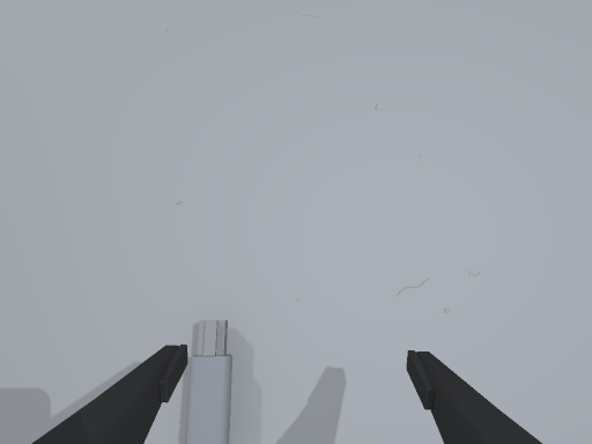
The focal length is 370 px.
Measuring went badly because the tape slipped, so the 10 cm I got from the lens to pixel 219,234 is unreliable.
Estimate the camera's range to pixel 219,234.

18.4 cm

